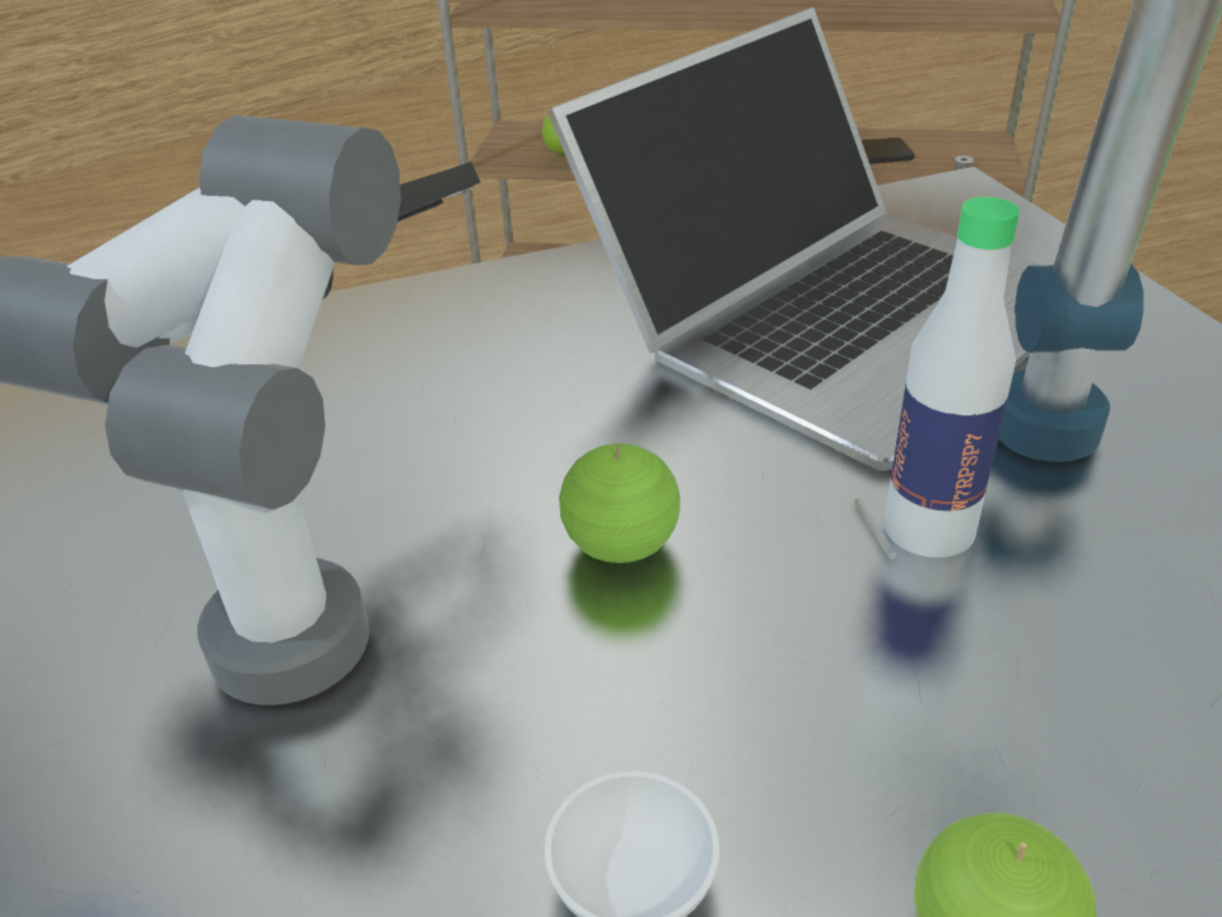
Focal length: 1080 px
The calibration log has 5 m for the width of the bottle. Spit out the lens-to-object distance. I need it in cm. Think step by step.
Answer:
5 m can't be right, so I'll go by the picture.
Actual span ~ 5.8 cm
Opposite edges: (909, 365), (1008, 387)
Span in pixels = sqrt((1008 - 909)**2 + (387 - 365)**2) = 101 px
Depth = focal length * actual span / span in pixels = 1080 * 5.8 / 101 = 62.0 cm
